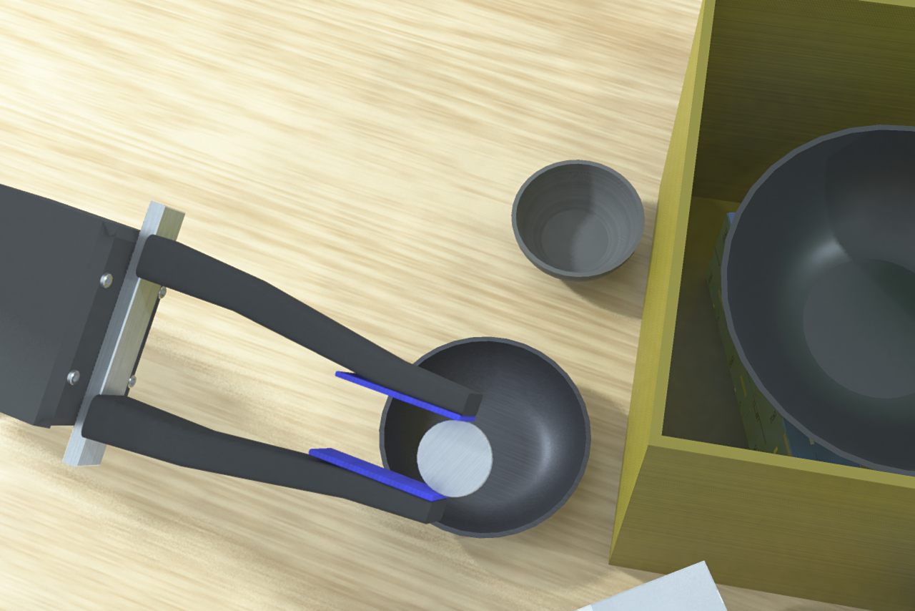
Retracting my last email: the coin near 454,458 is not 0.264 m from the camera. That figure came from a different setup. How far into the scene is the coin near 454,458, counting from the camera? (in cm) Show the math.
Actual span ~ 2.4 cm
Edge pixels: (417, 458), (492, 458)
Span in pixels = 492 - 417 = 75 px
Focal length ~ 1290 px
Depth = focal length * actual span / span in pixels = 1290 * 2.4 / 75 = 41.3 cm
